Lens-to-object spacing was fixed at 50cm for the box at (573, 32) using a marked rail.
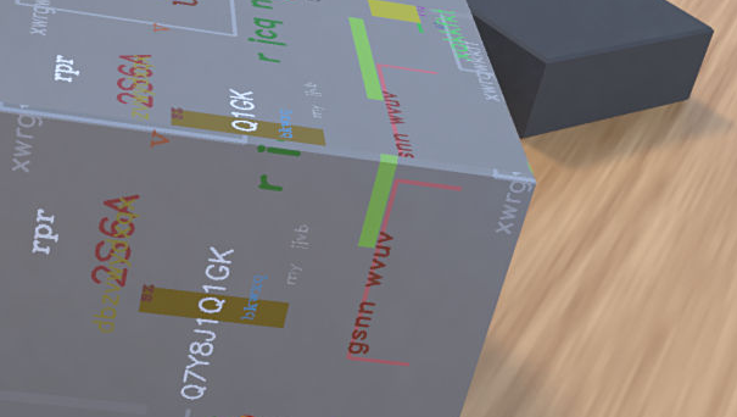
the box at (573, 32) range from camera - 50cm.
